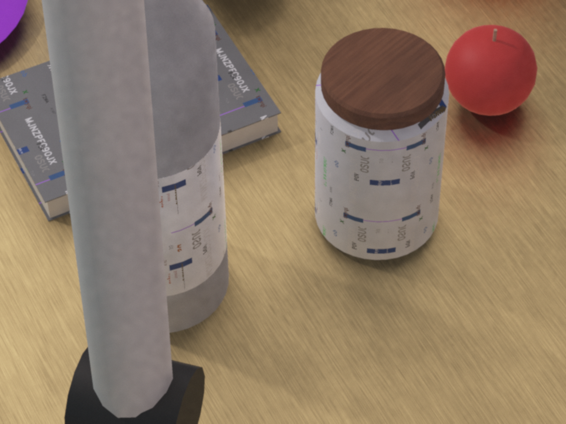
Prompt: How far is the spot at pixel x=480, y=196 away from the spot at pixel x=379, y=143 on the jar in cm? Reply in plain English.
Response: Taking depth into account, the spot at pixel x=379, y=143 on the jar and the spot at pixel x=480, y=196 are 16 cm apart.

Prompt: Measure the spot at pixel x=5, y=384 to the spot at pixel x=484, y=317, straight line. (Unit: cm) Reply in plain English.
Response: In the real scene, the spot at pixel x=5, y=384 and the spot at pixel x=484, y=317 are separated by 31 cm, point to point.

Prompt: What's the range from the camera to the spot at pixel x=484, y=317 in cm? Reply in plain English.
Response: The range from the camera to the spot at pixel x=484, y=317 is 119 cm.

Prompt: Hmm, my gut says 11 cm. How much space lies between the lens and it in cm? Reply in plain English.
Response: In camera coordinates, the spot at pixel x=484, y=317 has a depth of 119 cm.

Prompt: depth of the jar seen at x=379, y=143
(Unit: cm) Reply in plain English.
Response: Seen from the camera, the jar seen at x=379, y=143 lies at a depth of 112 cm.

